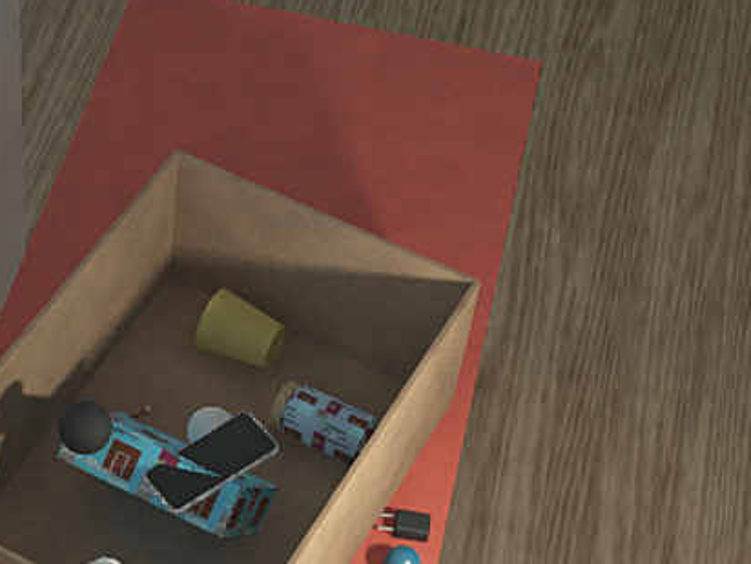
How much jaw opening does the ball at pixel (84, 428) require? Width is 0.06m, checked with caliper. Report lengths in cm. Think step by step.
True size = 6.0 cm (from the question)
No estimate is needed, so the answer is 6.0 cm.
